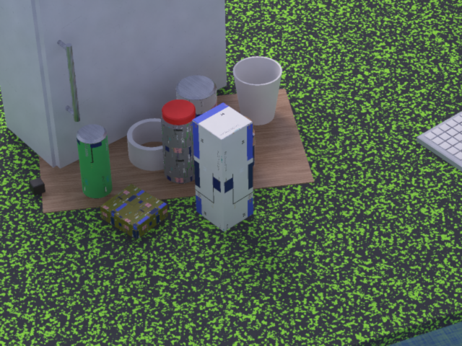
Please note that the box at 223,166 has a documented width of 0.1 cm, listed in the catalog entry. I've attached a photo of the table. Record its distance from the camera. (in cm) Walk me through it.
0.1 cm can't be right, so I'll go by the picture.
Real span ≈ 9.9 cm
Endpoints: (194, 168), (252, 165)
Span in the image = √((252 - 194)² + (168 - 165)²) = 58 px
Focal length ≈ 1360 px
Distance = focal length × real span / span in the image = 1360 × 9.9 / 58 = 232.1 cm
